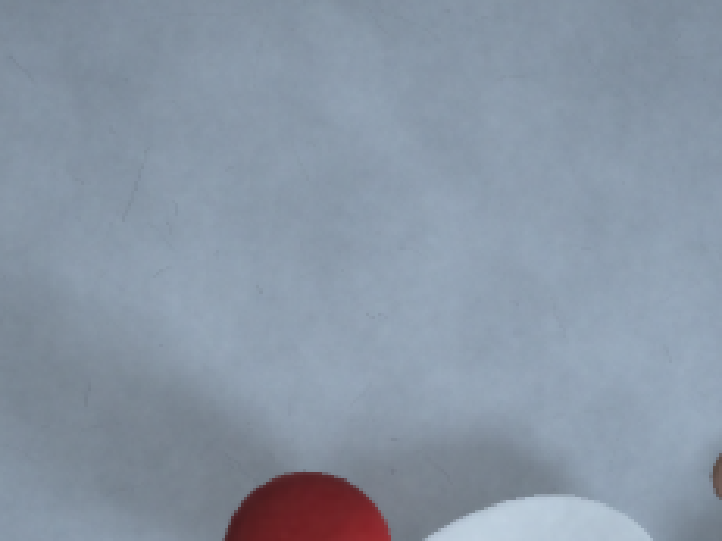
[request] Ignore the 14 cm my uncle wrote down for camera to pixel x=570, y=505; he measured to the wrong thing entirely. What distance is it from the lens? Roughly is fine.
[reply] approximately 27 cm
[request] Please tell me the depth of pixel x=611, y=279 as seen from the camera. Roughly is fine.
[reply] approximately 30 cm
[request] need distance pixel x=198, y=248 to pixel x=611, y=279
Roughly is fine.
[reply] approximately 16 cm
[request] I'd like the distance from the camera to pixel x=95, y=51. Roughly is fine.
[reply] approximately 24 cm
